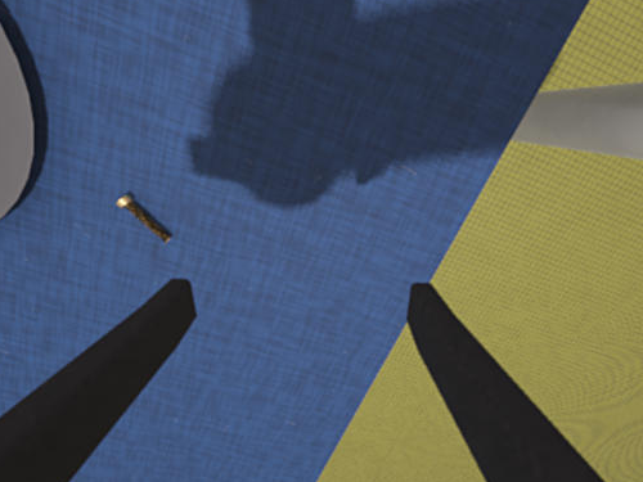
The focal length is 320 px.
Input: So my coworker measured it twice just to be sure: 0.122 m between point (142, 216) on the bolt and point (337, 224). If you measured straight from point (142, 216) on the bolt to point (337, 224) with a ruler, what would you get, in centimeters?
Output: 12.2
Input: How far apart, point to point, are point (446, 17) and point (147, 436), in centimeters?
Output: 38
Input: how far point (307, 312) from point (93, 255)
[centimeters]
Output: 15.1
